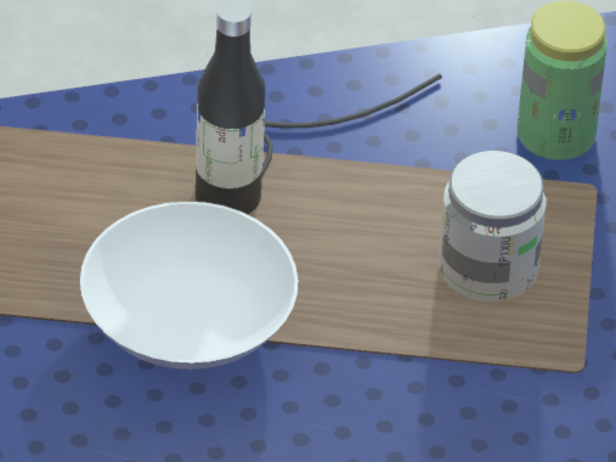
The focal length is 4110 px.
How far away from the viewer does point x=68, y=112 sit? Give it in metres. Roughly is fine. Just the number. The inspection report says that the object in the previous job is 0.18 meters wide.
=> 3.8
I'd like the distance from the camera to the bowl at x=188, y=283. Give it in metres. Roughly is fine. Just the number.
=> 3.6
